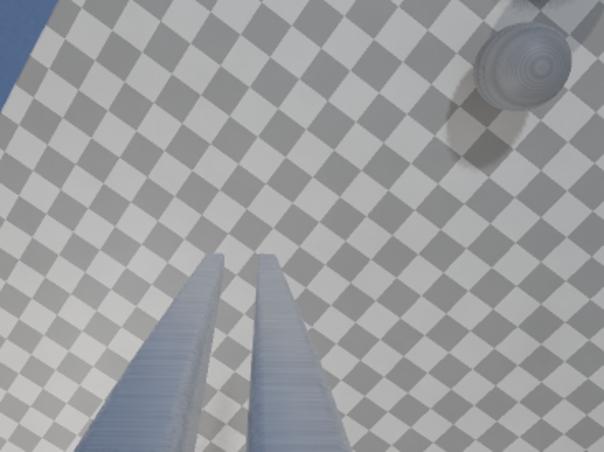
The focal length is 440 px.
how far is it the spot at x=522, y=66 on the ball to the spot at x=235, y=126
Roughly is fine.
0.15 meters

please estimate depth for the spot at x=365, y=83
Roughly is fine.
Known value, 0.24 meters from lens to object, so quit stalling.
0.24 meters

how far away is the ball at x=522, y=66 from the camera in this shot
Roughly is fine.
0.2 meters

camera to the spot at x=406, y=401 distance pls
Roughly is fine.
0.31 meters

